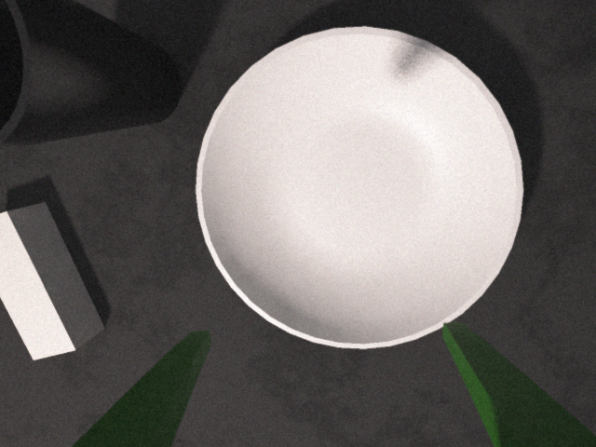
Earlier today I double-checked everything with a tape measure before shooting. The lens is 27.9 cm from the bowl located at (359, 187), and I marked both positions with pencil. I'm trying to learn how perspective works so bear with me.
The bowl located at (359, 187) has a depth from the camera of 27.9 cm.
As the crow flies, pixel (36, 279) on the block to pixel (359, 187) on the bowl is 26.5 cm.
